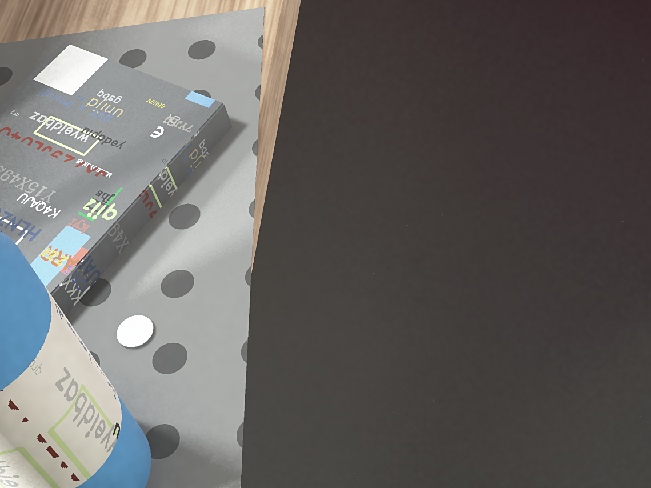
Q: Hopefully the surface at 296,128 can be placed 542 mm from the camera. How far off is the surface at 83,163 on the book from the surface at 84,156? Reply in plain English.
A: roughly 4 mm
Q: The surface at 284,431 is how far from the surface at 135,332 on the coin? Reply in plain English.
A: Straight line: 1009 mm.
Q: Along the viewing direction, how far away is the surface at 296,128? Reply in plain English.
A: 1828 mm or so.
